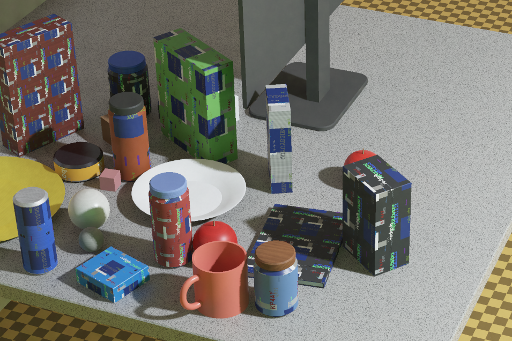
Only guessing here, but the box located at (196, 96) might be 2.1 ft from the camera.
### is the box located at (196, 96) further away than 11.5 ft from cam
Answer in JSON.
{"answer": false}

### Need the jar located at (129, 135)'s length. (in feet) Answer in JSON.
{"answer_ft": 0.5}

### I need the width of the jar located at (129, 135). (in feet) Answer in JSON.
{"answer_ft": 0.2}

